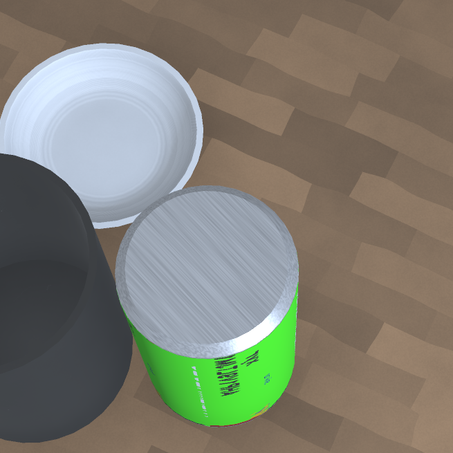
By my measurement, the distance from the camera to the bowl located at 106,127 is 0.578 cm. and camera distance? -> About 0.578m, going by the photo. Is 0.578 cm a typo?
